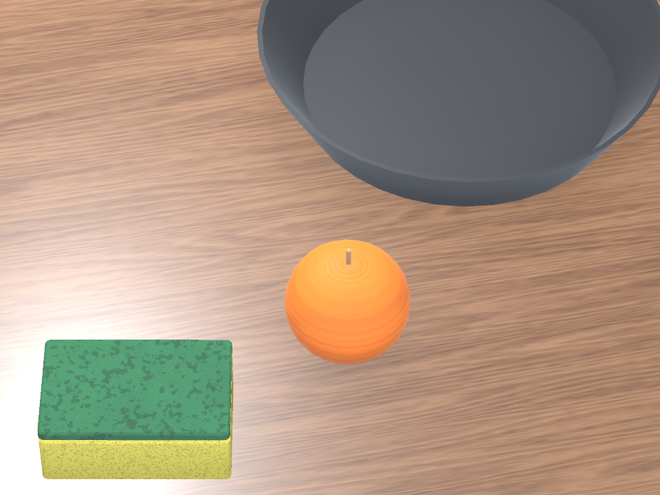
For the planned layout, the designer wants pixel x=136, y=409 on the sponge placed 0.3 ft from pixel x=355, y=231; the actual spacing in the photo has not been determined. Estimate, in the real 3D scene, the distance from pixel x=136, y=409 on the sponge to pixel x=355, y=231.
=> 0.7 ft.
